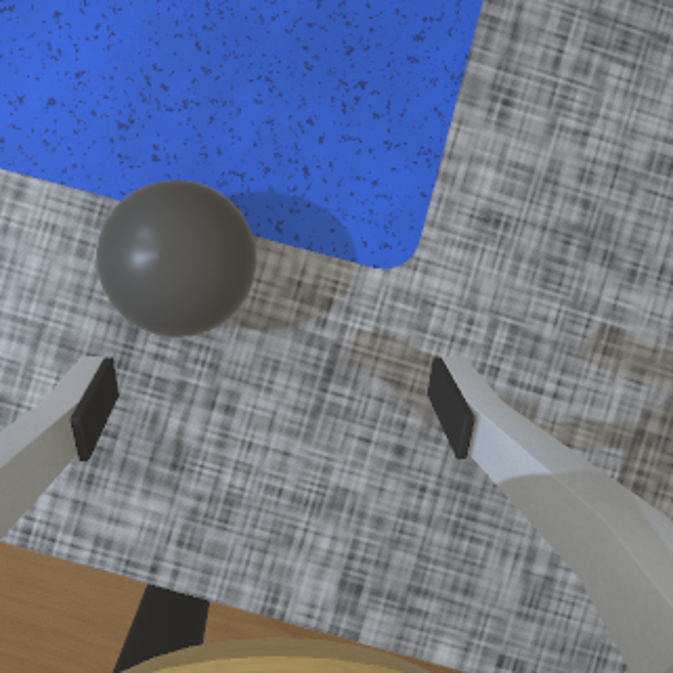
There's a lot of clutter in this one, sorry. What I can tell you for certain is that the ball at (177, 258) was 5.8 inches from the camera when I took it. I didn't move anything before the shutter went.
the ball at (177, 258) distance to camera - 5.8 inches
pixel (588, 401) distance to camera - 9.3 inches
